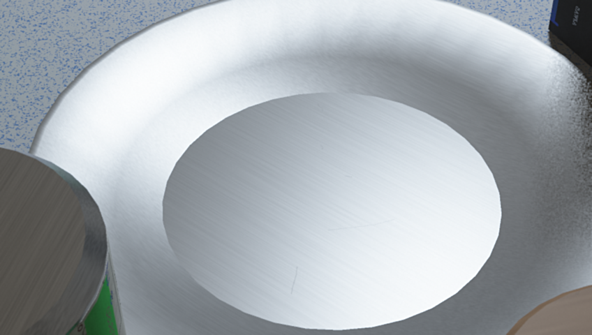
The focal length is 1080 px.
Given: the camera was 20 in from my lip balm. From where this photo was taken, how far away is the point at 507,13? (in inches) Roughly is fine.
19 in.
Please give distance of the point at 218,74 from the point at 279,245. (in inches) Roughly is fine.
~4 in
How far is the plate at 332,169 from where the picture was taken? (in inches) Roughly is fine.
15 in, roughly.
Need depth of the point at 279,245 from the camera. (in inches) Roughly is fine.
The depth is 14 in.
